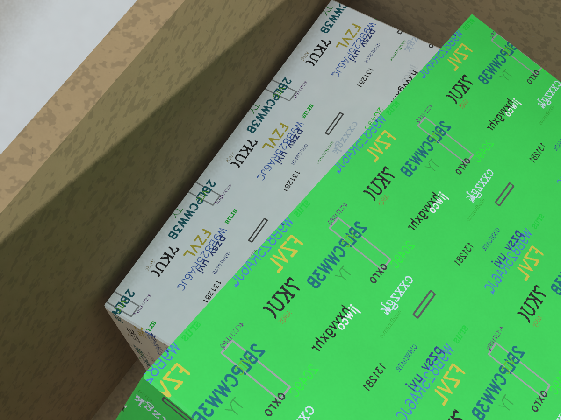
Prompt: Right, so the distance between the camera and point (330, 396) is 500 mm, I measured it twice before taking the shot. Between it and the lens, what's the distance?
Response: 500 mm

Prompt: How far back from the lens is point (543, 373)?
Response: 546 mm

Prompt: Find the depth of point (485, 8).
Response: 743 mm

